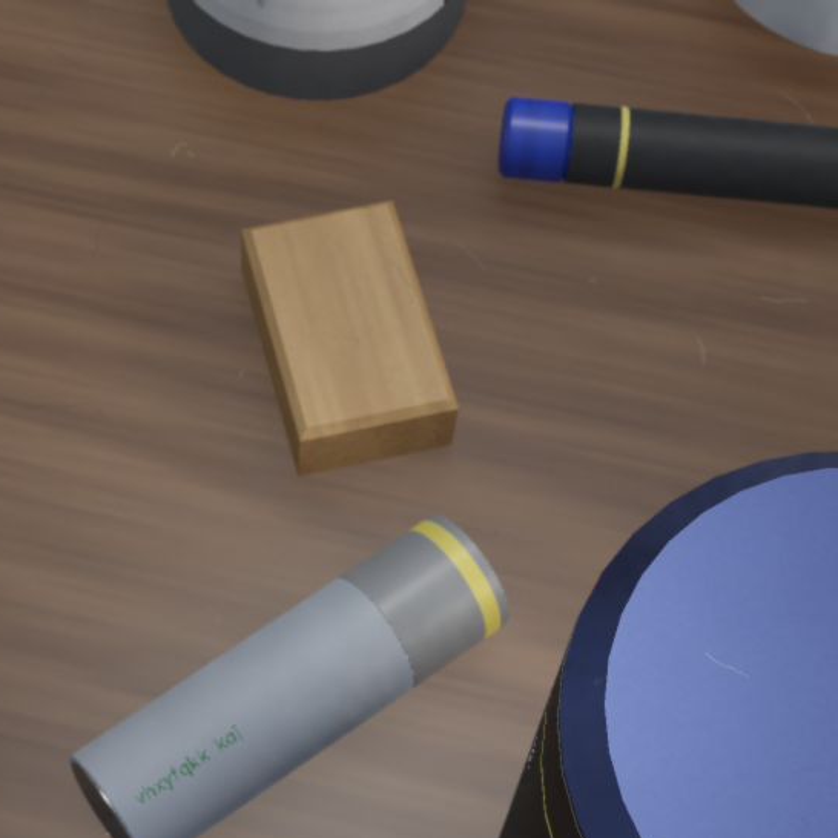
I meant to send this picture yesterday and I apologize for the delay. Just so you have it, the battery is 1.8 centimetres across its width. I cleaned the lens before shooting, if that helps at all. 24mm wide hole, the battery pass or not Yep
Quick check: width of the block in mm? 25mm
